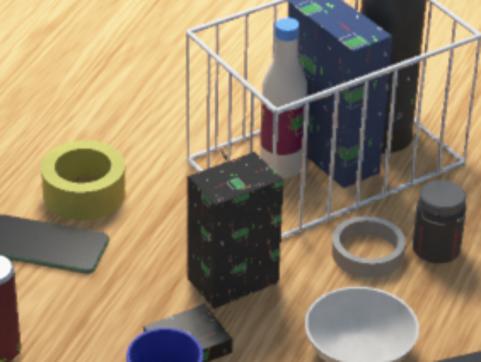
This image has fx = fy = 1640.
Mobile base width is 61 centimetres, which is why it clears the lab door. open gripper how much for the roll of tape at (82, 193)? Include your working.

Depth ≈ 215.4 cm
Edge pixels: (41, 180), (125, 180)
Apparent size = 125 - 41 = 84 px
Physical size = depth * apparent size / focal length = 215.4 * 84 / 1640 = 11.0 cm
